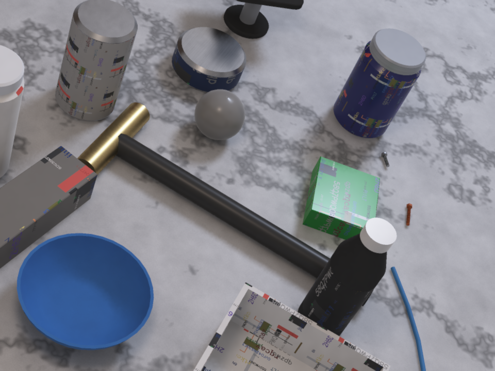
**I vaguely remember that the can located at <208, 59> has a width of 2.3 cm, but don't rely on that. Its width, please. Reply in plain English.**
Somewhere near 8.3 cm.

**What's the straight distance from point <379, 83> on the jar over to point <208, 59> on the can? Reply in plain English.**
approx 20 cm

